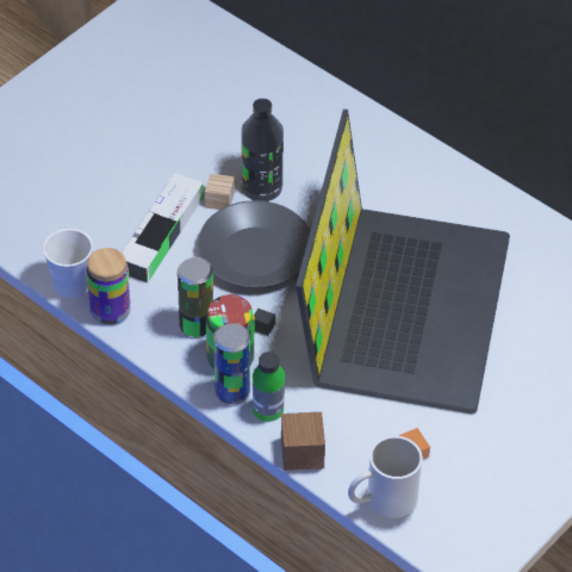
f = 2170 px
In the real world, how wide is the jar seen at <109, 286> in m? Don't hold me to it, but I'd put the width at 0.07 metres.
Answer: 0.06
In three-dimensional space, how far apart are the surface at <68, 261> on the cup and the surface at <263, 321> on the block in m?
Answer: 0.33
